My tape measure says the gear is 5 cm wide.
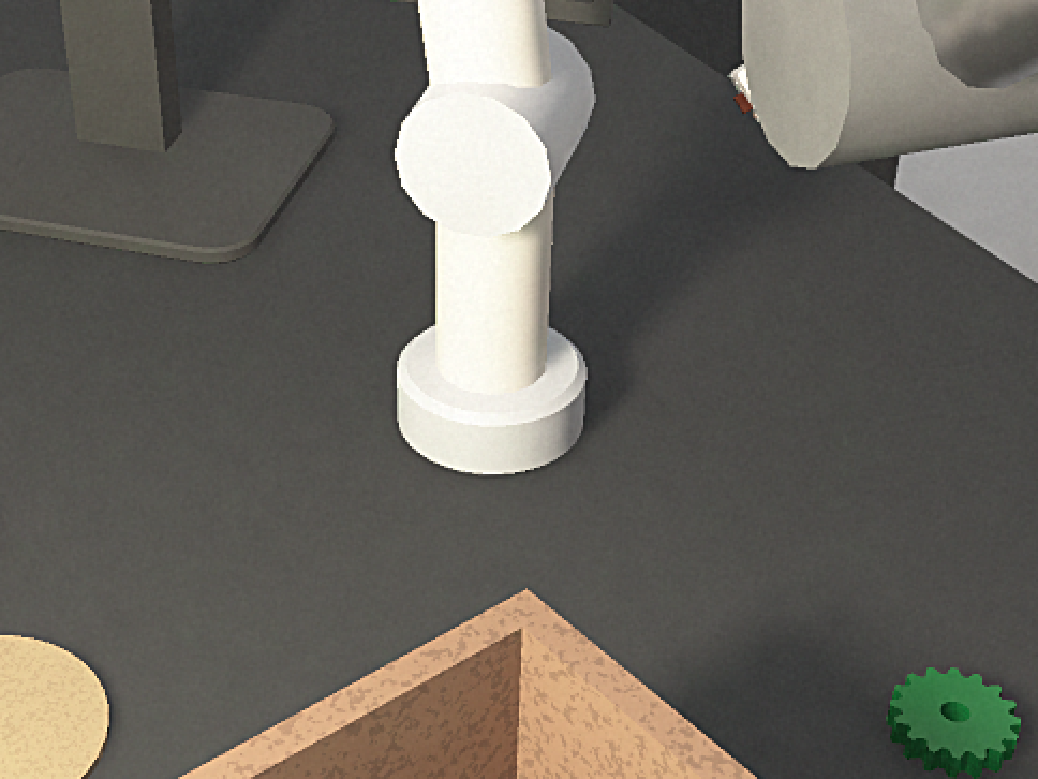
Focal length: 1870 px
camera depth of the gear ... 77 cm
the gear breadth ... 5 cm
